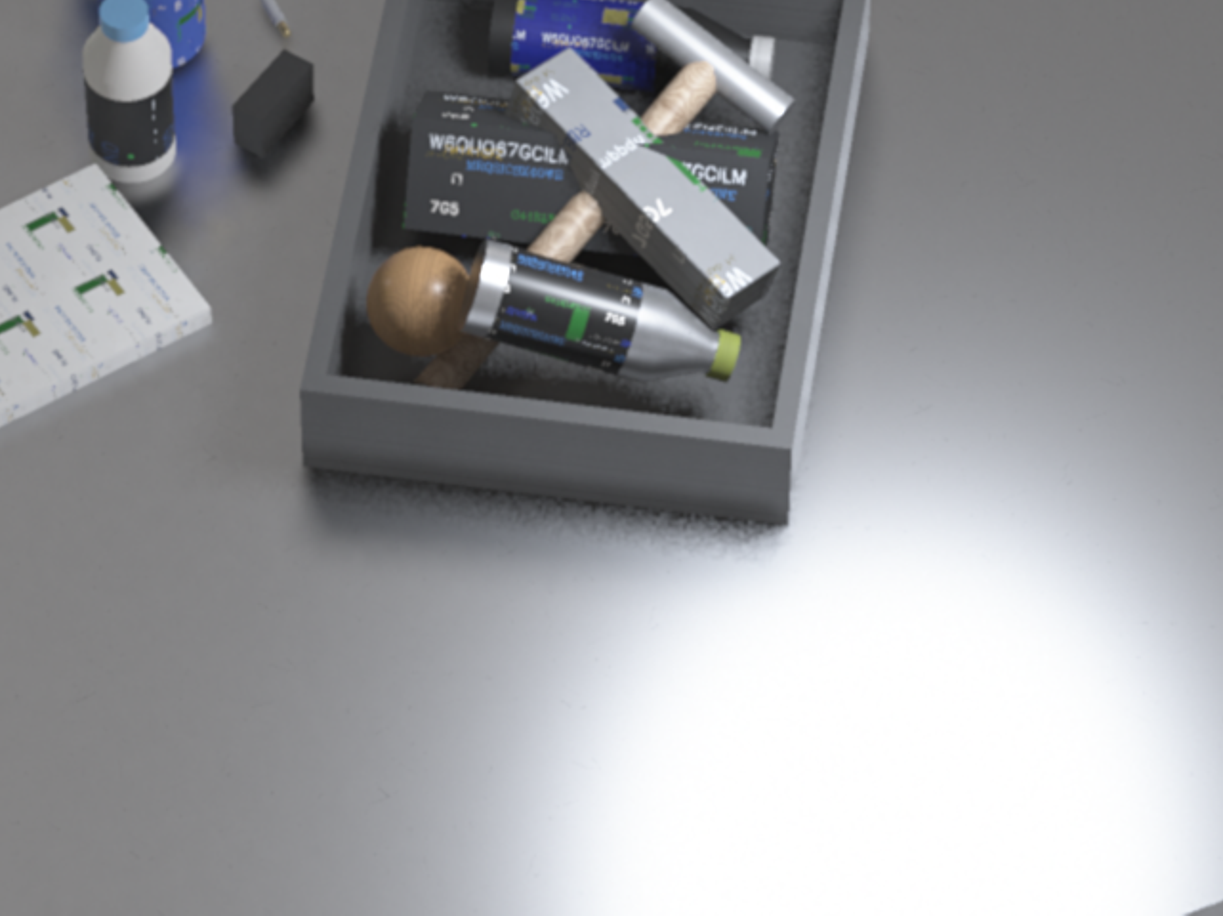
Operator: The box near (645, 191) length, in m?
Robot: 0.2 m
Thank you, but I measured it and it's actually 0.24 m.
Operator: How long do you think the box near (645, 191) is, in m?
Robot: 0.24 m
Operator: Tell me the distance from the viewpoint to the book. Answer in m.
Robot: 5.47 m
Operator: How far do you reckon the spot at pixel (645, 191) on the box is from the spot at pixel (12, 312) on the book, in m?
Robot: 0.48 m
